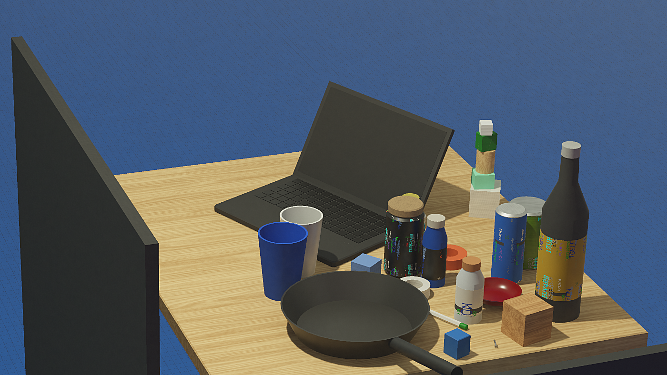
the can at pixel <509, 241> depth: 321 cm.
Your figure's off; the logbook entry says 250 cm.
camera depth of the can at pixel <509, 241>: 250 cm.
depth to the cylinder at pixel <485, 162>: 269 cm.
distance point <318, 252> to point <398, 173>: 19 cm.
